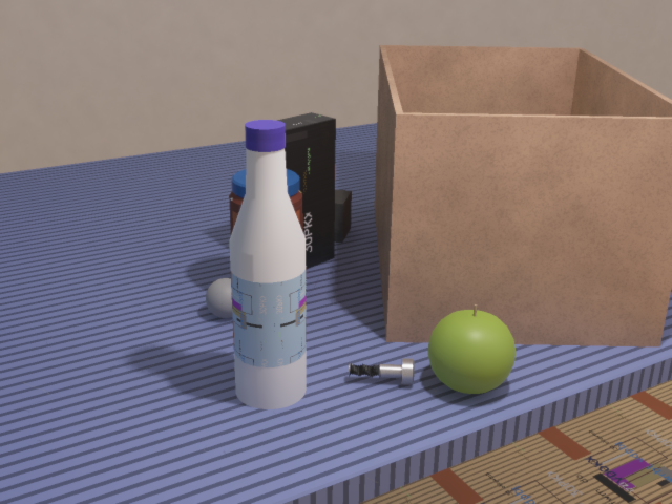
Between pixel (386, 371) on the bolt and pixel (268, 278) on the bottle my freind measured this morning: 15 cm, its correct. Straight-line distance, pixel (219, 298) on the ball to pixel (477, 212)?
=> 26.6 cm
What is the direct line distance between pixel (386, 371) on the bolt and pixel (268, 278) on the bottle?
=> 15 cm
